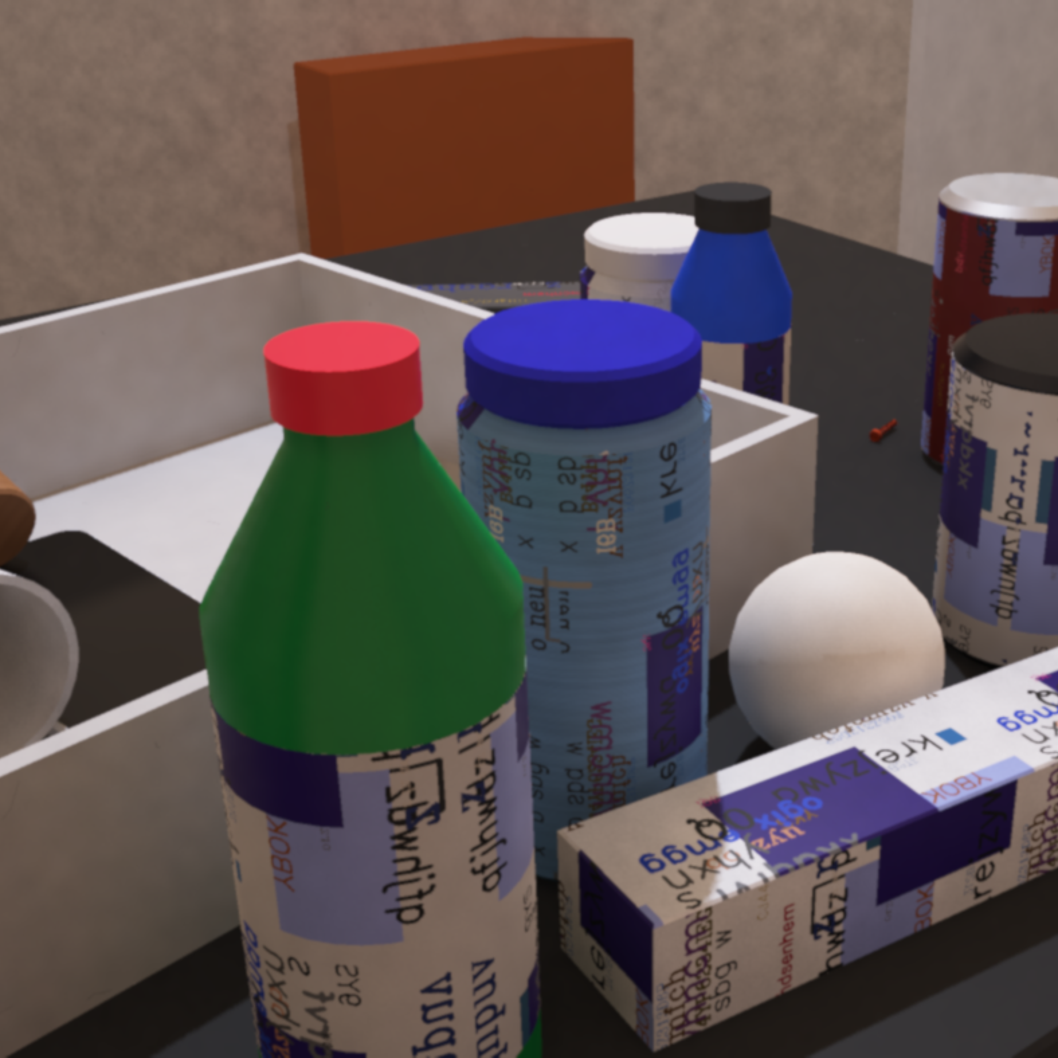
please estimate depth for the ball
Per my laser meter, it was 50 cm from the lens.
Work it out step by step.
Depth ≈ 50.0 cm, as given
Answer: 50.0 cm
